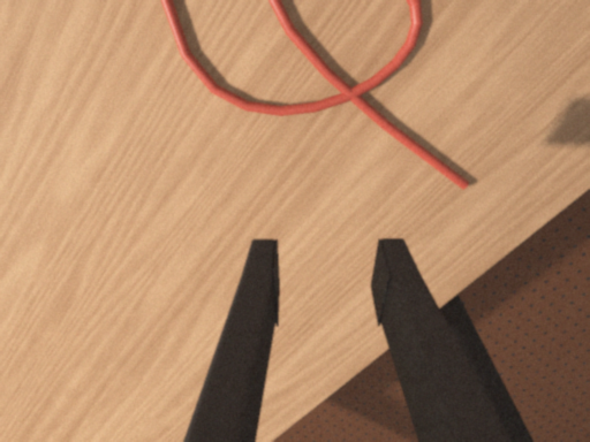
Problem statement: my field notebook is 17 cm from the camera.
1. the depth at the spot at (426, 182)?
23.4 cm.
